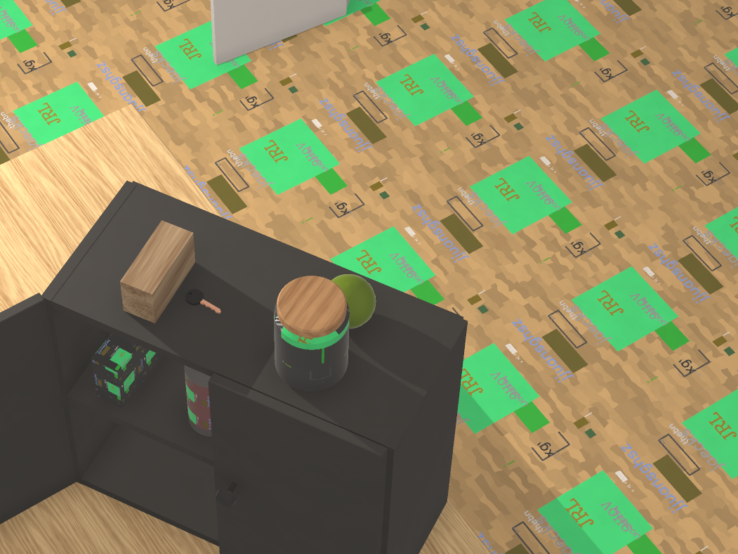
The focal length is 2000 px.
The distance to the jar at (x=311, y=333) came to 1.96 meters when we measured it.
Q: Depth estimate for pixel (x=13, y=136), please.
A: ~3.45 meters
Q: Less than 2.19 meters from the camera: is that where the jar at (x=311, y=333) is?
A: Yes
